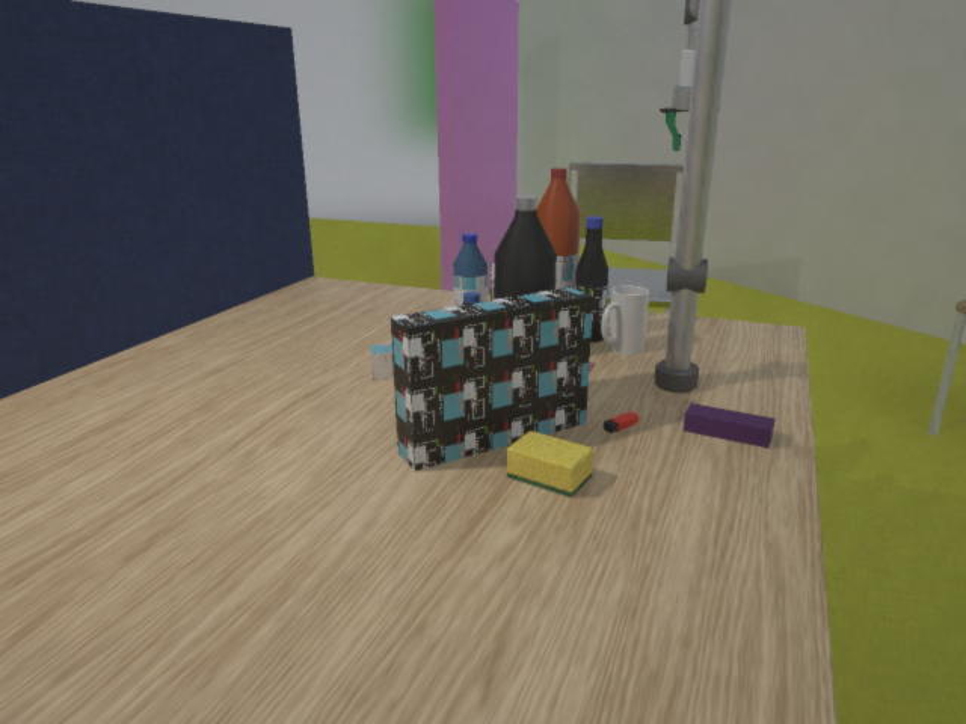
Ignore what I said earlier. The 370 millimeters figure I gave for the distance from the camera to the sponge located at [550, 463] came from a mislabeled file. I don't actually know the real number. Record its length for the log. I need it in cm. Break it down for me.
Distance from the camera ≈ 85.4 cm
Edge pixels: (508, 452), (591, 475)
Size in pixels = √((591 − 508)² + (475 − 452)²) = 86 px
Focal length ≈ 710 px
True size = distance from the camera × size in pixels ÷ focal length = 85.4 × 86 ÷ 710 = 10.3 cm
